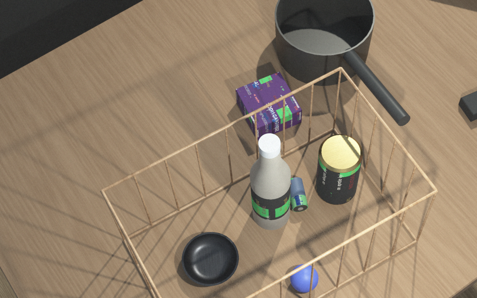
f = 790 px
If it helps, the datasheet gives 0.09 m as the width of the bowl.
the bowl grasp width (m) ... 0.09
